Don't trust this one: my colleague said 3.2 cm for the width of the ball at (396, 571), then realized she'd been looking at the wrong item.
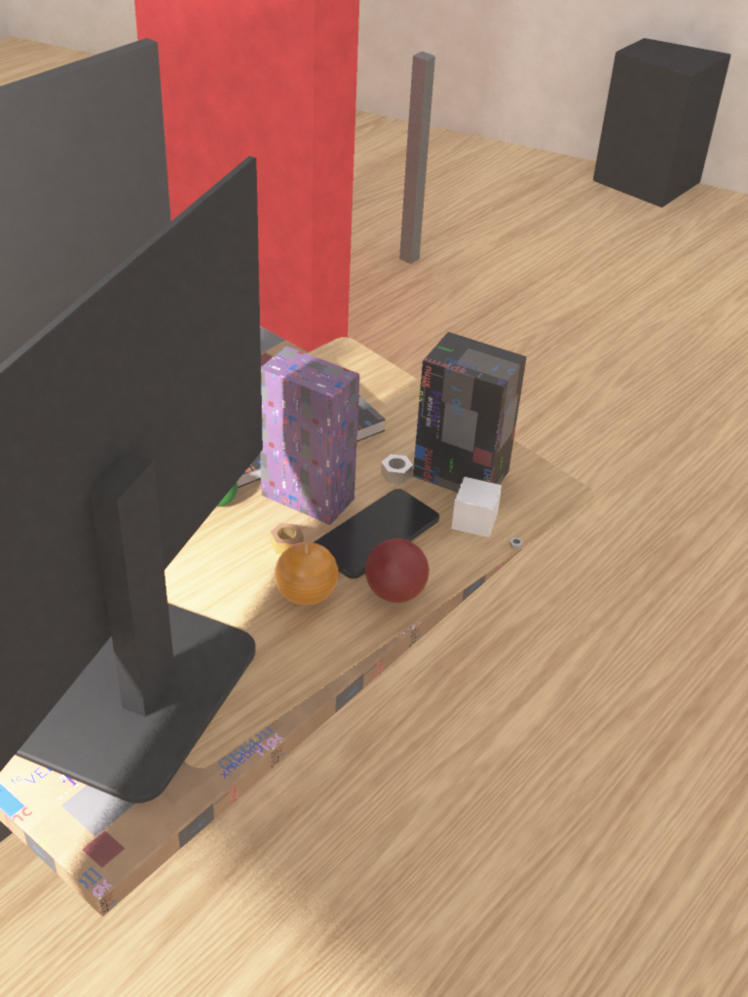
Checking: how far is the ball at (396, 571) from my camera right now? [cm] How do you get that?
Real size ≈ 6.5 cm
Edge pixels: (365, 570), (429, 570)
Size in pixels = 429 − 365 = 64 px
Focal length ≈ 1200 px
Depth = focal length × real size ÷ size in pixels = 1200 × 6.5 ÷ 64 = 121.9 cm
